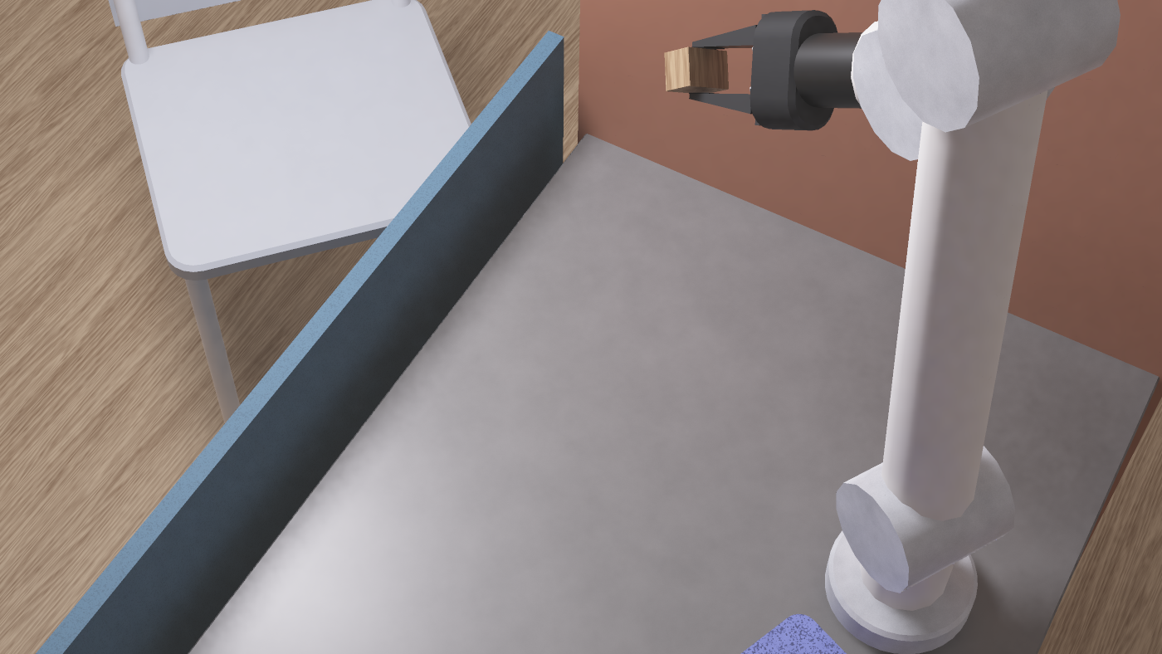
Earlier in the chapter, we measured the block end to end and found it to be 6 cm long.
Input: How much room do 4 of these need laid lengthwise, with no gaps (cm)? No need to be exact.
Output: 24 cm
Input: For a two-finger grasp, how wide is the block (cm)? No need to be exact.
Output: 4 cm
